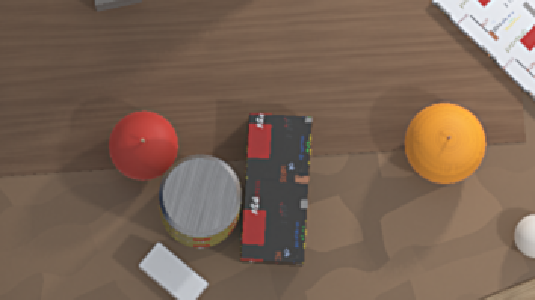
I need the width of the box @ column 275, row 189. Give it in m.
0.06

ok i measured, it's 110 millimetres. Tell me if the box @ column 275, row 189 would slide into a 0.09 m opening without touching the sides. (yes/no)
No.

